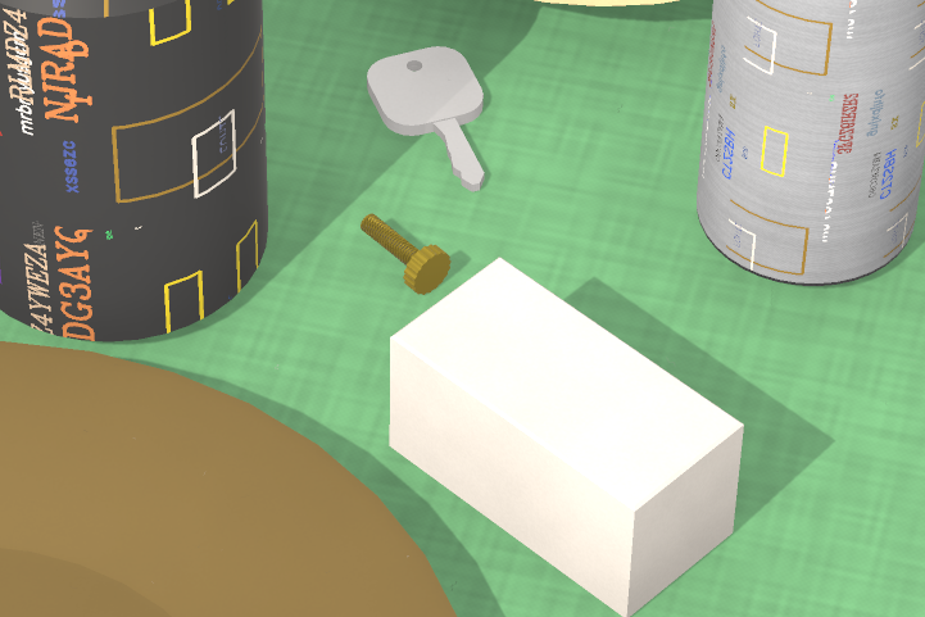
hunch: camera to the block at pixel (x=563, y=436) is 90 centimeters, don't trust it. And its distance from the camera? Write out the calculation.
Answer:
Physical span ≈ 5.1 cm
Endpoints: (497, 523), (627, 345)
Apparent span = √((627 - 497)² + (523 - 345)²) = 220 px
Focal length ≈ 3990 px
Depth = focal length · physical span / apparent span = 3990 · 5.1 / 220 = 92.5 cm
